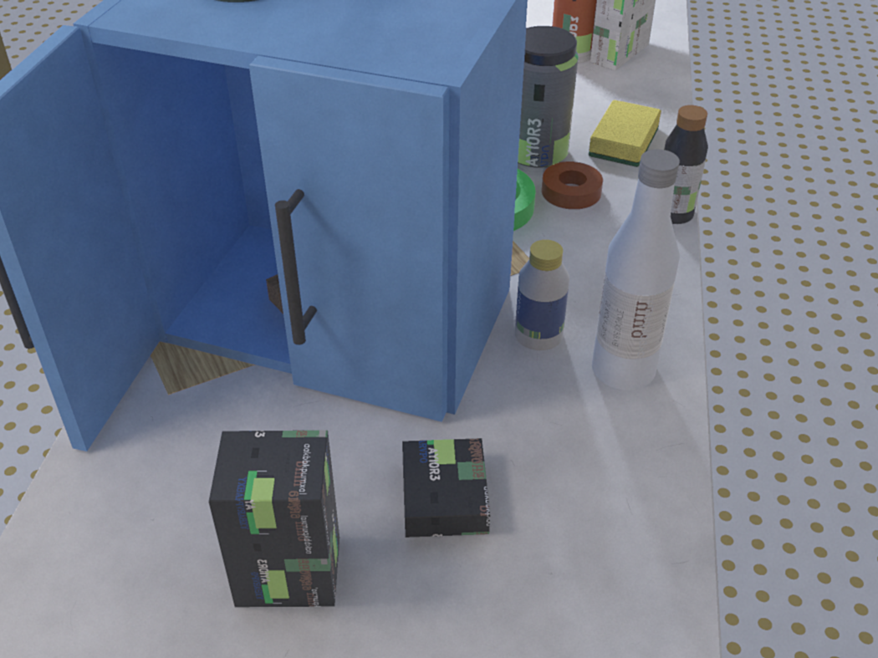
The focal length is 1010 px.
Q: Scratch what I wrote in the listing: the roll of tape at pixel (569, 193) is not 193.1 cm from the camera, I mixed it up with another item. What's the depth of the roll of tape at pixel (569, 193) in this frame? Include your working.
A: Real span ≈ 6.7 cm
Opposite edges: (542, 183), (601, 187)
Span in pixels = sqrt((601 - 542)^2 + (187 - 183)^2) = 59 px
Depth = focal length * real span / span in pixels = 1010 * 6.7 / 59 = 114.7 cm
